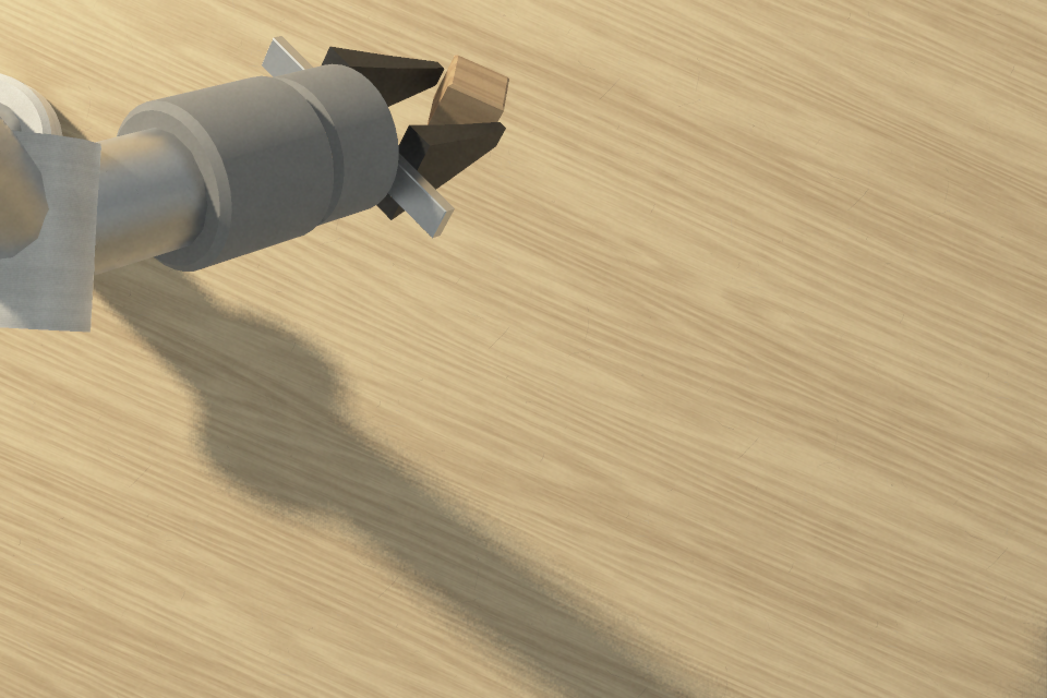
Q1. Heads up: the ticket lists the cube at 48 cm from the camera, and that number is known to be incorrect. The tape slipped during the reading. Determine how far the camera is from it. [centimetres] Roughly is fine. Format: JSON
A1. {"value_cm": 79}

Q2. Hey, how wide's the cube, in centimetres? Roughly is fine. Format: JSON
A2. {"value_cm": 3}

